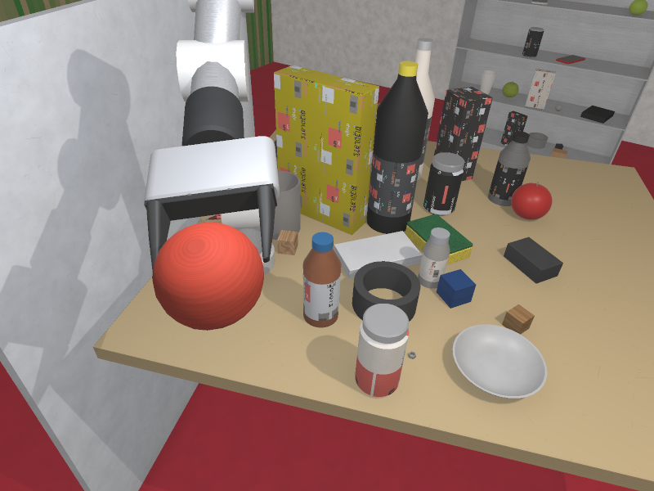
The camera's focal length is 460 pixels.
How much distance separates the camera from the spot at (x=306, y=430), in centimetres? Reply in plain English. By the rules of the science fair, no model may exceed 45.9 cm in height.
Roughly 136.8 centimeters from the viewpoint.

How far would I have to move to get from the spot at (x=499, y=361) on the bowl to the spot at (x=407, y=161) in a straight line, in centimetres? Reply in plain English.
Approximately 36.2 centimeters.

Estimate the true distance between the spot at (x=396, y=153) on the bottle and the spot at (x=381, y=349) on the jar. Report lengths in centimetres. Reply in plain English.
They're about 38.1 centimeters apart.

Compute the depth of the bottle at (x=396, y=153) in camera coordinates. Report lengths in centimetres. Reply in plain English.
Roughly 79 centimeters from the viewpoint.

